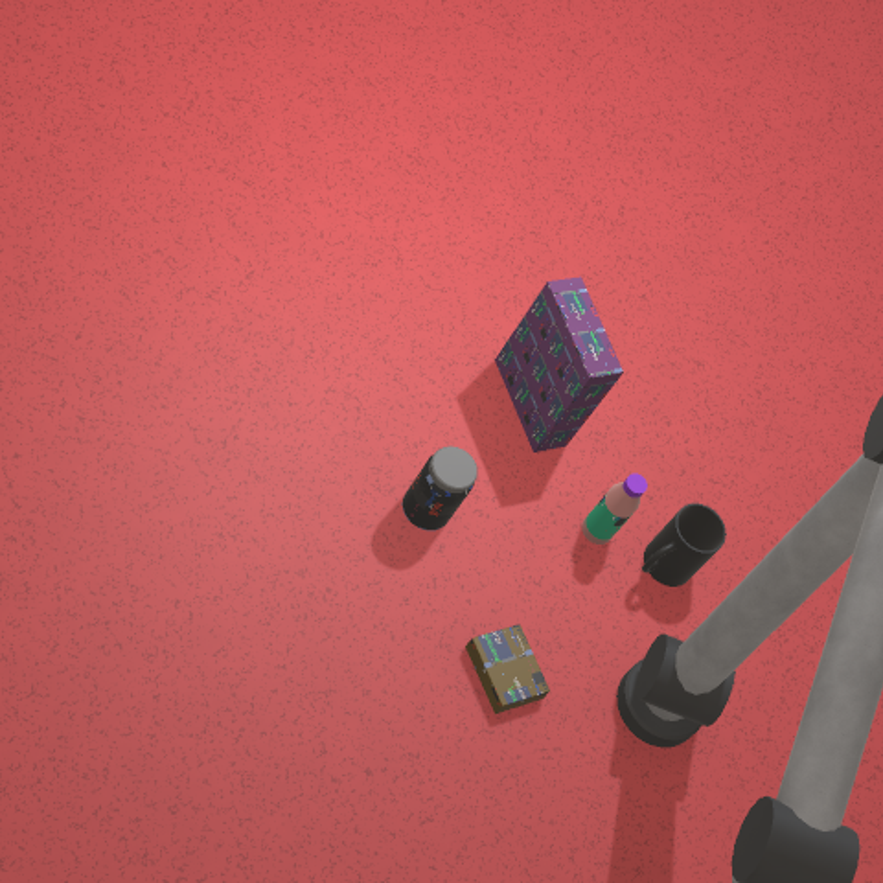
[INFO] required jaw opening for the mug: 0.07 m
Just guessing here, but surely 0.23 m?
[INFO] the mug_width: 0.07 m
